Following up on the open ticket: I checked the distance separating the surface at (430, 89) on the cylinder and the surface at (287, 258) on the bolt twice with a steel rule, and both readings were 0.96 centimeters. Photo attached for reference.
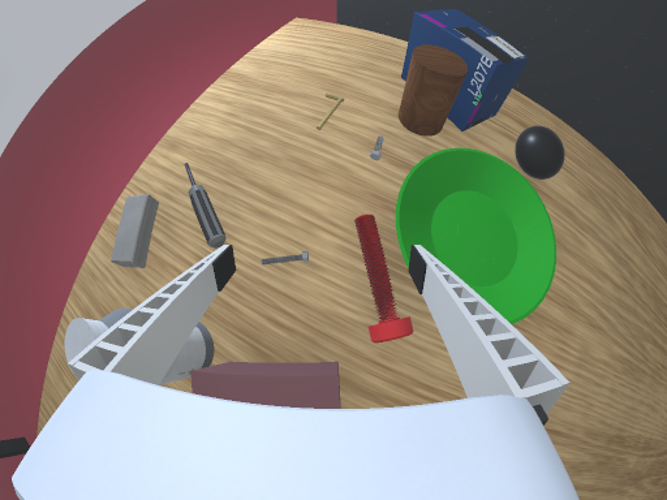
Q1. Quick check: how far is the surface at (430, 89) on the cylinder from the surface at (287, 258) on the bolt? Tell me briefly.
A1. That 0.96 centimeters doesn't fit this picture. I'd estimate 18.4 centimeters.

